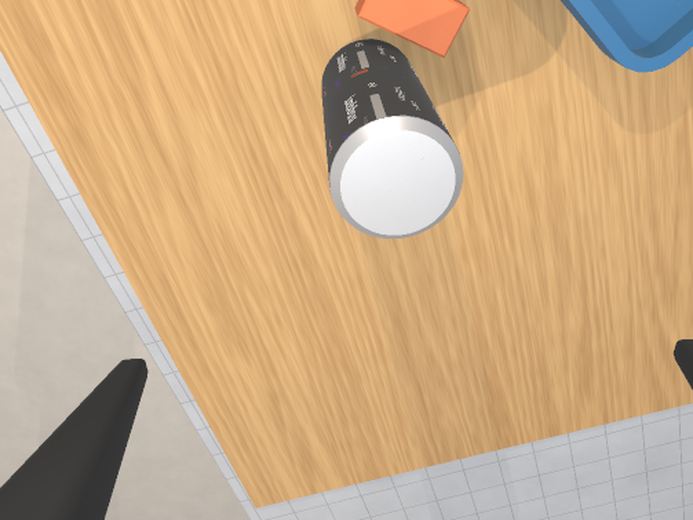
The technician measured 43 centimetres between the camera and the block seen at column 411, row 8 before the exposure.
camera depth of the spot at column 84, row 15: 45.3 centimetres
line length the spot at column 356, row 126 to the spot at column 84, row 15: 25.5 centimetres
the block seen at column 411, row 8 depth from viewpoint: 43 centimetres
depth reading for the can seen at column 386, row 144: 32.4 centimetres
